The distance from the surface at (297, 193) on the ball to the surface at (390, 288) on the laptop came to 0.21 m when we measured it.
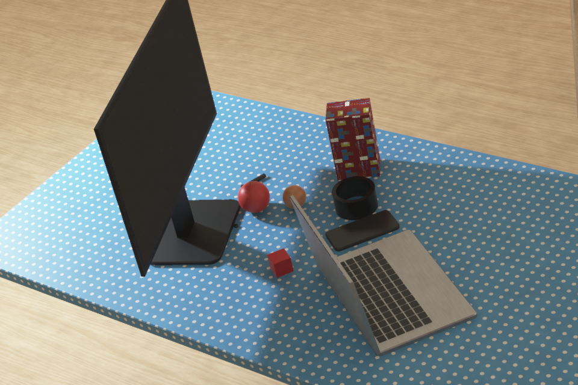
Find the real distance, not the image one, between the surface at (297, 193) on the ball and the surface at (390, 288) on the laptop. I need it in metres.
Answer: 0.21 m
